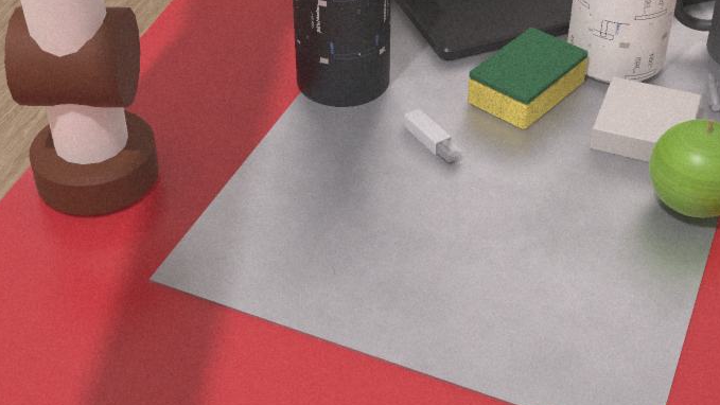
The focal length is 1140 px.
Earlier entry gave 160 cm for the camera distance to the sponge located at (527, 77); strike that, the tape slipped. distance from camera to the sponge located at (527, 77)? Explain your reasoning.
Physical span ≈ 6.3 cm
Edges: (503, 46), (552, 106)
Span in the image = √((552 - 503)² + (106 - 46)²) = 77 px
Depth = focal length · physical span / span in the image = 1140 · 6.3 / 77 = 93.3 cm
